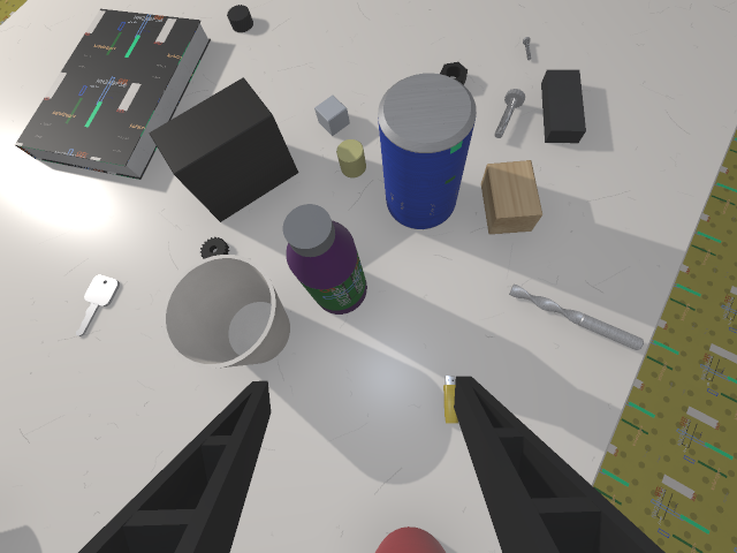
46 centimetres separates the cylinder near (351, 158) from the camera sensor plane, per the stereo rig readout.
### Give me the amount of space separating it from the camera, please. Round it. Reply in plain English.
The distance between the lens and the cylinder near (351, 158) is 46 centimetres.

